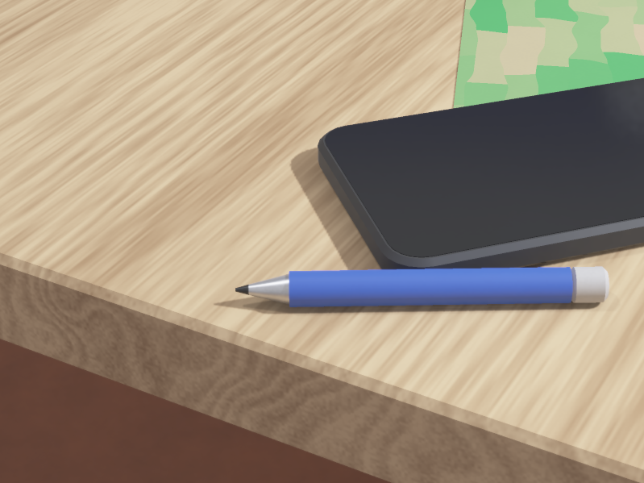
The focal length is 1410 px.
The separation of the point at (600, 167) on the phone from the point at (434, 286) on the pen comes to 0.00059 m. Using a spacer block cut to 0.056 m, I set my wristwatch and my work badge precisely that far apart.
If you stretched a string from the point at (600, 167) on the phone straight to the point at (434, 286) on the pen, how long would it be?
I think there's been a mix-up: it looks like 0.071 m, not 0.00059 m.
